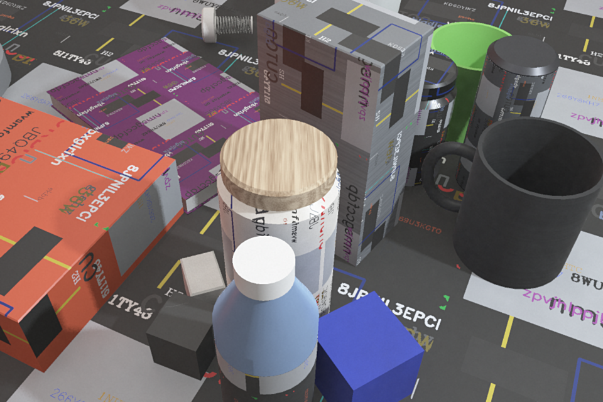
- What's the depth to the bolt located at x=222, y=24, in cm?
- 70.8 cm
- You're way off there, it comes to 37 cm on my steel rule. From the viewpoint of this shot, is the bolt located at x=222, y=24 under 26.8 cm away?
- No
